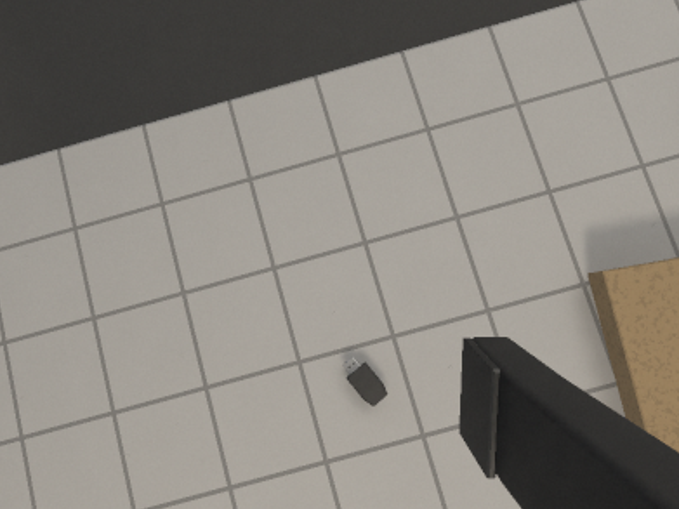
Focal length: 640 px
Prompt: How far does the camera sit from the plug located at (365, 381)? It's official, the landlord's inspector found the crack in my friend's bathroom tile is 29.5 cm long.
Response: 37.6 cm

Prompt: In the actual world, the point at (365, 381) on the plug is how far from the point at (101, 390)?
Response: 15.7 cm

